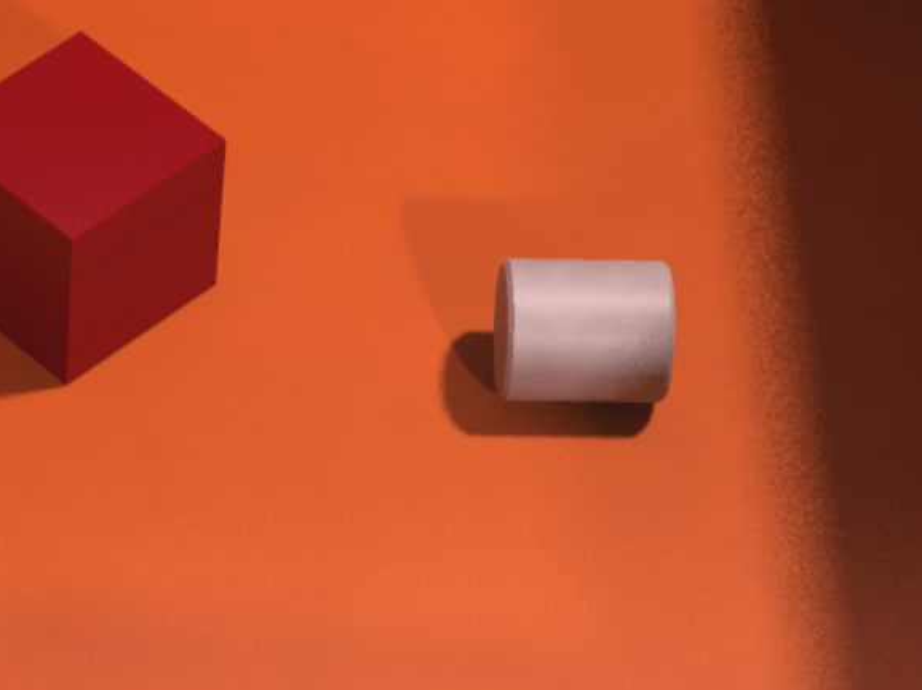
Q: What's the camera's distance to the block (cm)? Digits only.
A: 114.4
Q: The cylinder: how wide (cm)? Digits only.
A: 4.3
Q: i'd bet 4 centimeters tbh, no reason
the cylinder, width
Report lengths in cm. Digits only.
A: 4.3
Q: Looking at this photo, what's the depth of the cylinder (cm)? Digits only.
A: 115
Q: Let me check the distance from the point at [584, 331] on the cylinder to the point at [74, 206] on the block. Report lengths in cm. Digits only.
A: 12.5
